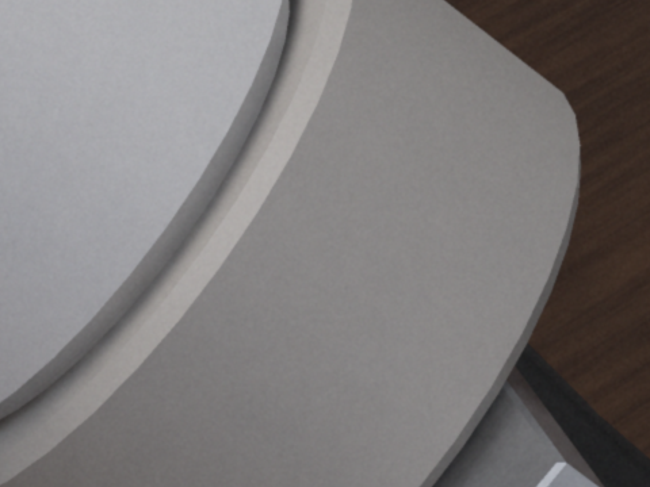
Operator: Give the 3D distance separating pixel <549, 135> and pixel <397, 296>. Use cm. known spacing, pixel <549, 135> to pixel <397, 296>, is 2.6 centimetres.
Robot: 2.6 centimetres
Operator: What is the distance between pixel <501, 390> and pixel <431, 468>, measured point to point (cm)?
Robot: 0.9 centimetres
